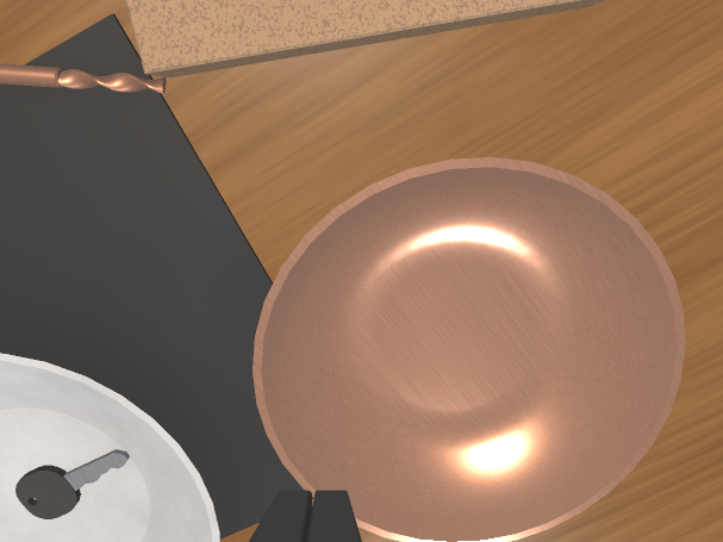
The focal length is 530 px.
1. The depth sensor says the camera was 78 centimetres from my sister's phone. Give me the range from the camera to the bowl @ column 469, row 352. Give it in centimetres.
21.1
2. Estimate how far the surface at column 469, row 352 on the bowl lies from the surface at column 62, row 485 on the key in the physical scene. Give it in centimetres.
17.7
